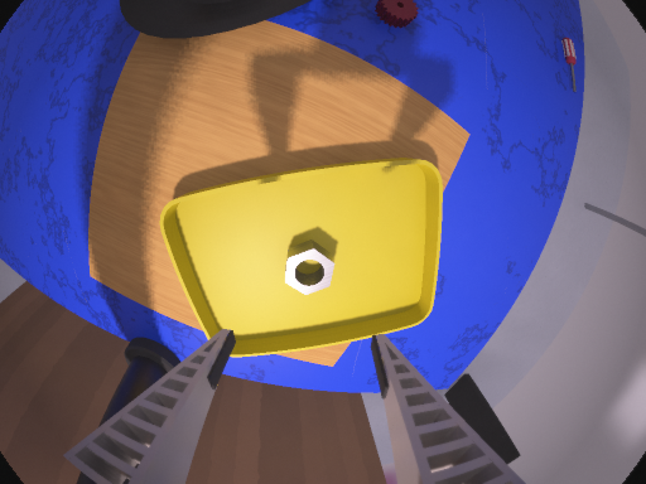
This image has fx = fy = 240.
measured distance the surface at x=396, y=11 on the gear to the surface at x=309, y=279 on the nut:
24.9cm
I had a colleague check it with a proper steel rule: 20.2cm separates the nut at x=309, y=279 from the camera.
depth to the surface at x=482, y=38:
14.1cm
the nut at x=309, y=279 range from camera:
20.2cm
